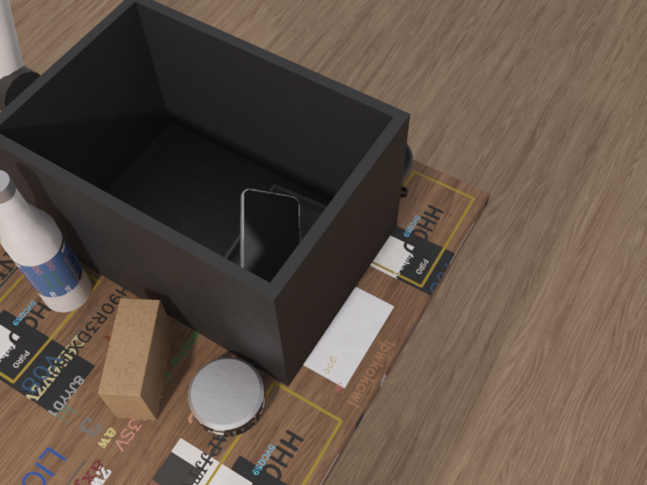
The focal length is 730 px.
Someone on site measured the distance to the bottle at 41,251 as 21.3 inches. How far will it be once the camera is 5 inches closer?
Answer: 16.3 inches
